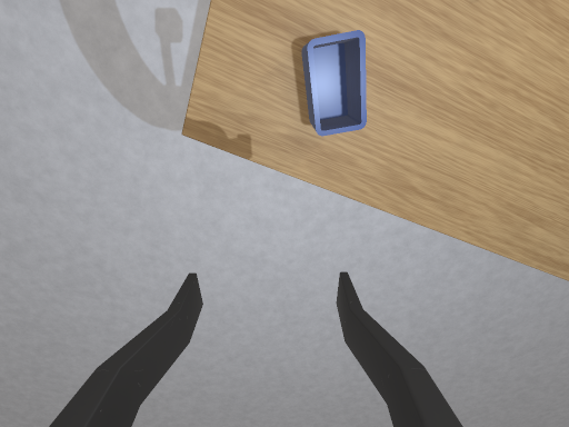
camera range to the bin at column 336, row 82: 40.6 cm
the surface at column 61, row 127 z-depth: 109.9 cm
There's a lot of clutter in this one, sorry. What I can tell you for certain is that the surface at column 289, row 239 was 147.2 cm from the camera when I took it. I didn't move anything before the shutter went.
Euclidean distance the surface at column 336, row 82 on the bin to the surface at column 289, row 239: 110.8 cm
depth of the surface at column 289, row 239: 147.2 cm
